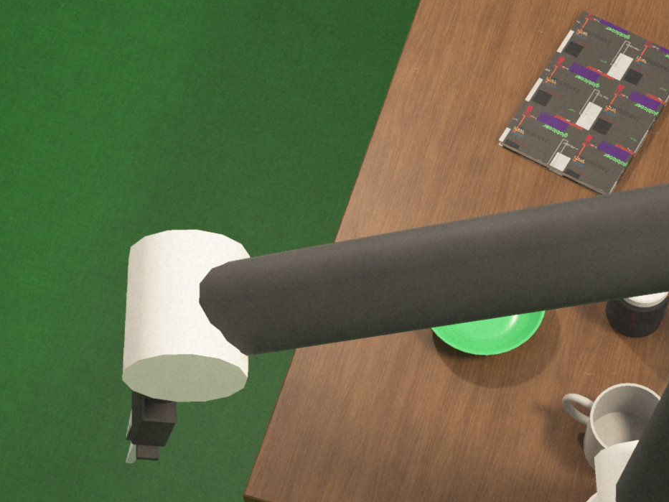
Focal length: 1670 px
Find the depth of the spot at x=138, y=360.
1.31 m
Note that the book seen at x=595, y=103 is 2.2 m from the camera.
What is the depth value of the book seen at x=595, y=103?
2.2 m
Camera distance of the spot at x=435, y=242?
1.29 m
